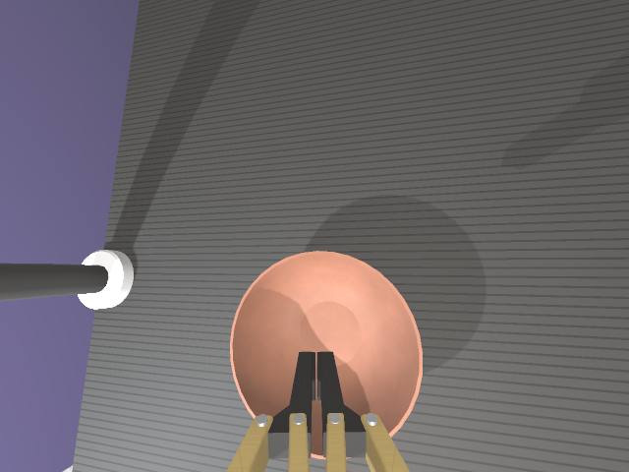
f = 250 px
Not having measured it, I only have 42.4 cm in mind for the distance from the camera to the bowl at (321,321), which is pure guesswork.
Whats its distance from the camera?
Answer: Around 31.3 cm.
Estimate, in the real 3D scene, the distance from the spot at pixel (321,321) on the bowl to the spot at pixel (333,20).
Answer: About 44.3 cm apart.
